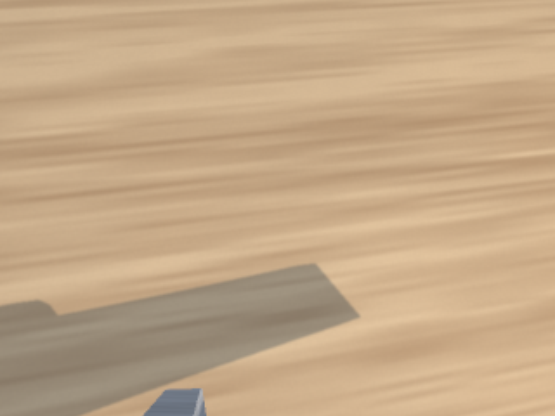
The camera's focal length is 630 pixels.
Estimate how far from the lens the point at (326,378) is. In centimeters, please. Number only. 12.8
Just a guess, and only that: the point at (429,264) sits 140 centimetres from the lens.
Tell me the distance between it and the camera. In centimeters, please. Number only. 14.1
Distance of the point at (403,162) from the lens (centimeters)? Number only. 15.2
